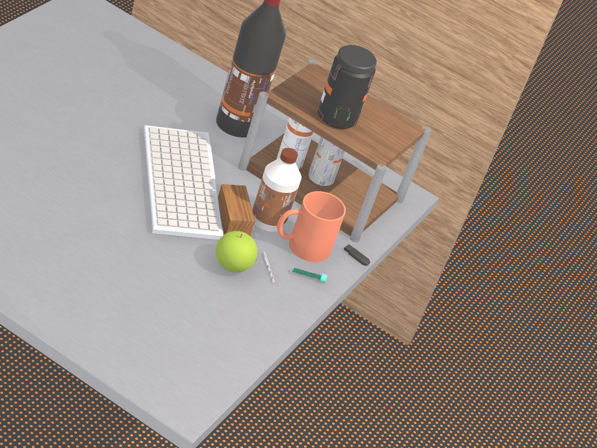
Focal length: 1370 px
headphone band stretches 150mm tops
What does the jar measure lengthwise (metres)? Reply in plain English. Along its longest axis, the jar measures 0.16 metres.
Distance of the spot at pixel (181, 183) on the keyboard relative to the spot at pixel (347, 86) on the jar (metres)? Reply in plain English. A string stretched from the spot at pixel (347, 86) on the jar to the spot at pixel (181, 183) on the keyboard would measure 0.36 metres.
